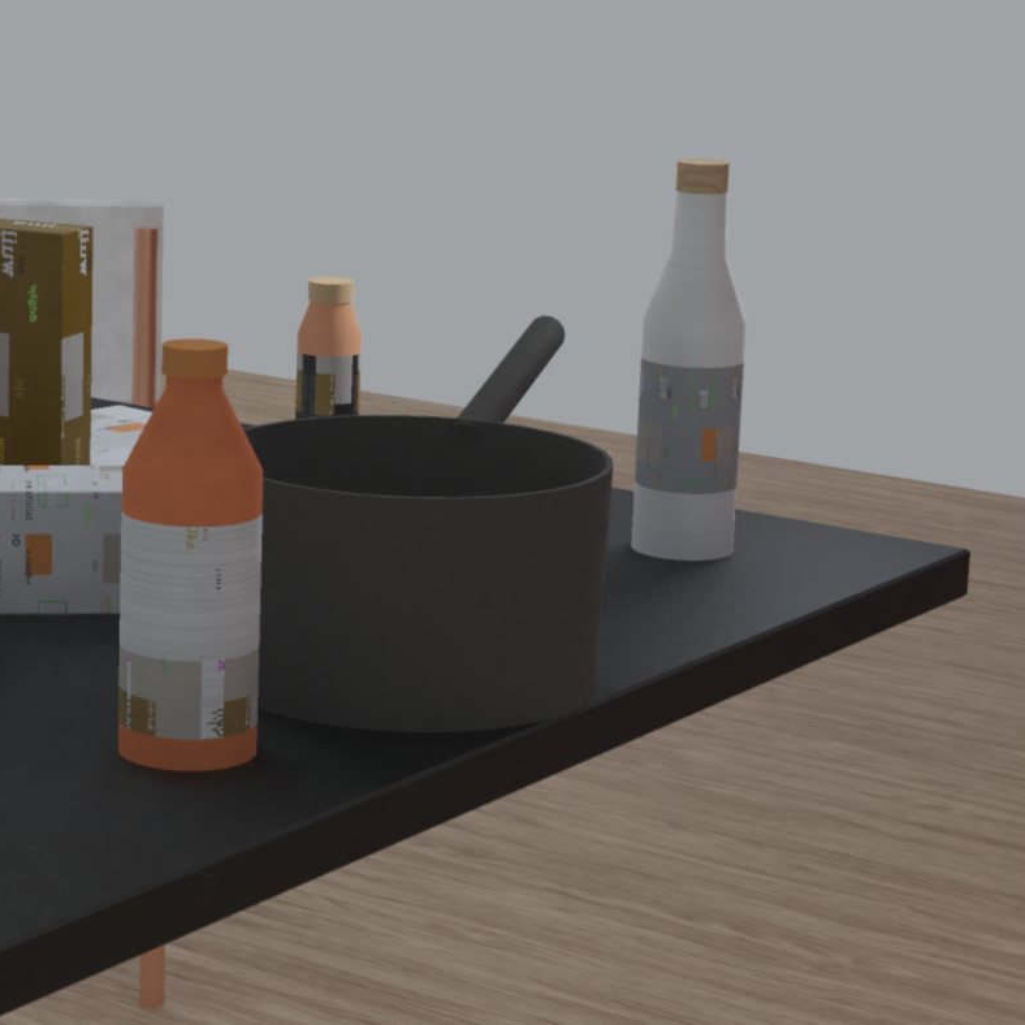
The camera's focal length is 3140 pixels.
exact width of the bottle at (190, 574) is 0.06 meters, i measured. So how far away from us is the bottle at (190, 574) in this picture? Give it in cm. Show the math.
Actual size: about 6.0 cm (your figure)
Endpoints: (120, 553), (261, 555)
Apparent size = sqrt((261 - 120)^2 + (555 - 553)^2) = 141 px
Depth = focal length * actual size / apparent size = 3140 * 6.0 / 141 = 133.6 cm
